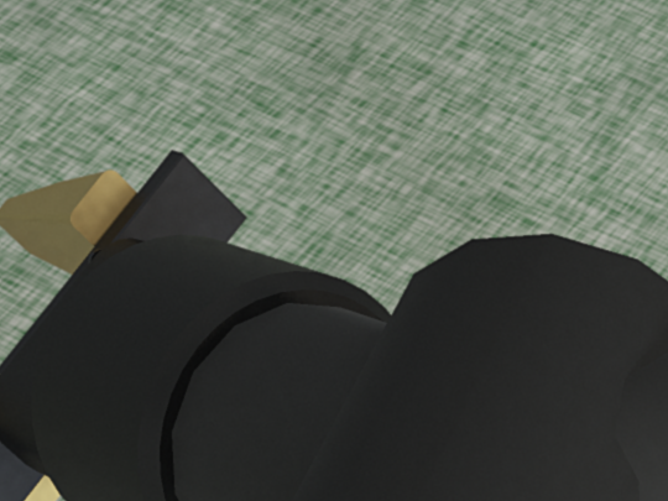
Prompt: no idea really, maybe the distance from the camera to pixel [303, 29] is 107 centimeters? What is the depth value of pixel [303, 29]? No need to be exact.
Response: 136 centimeters

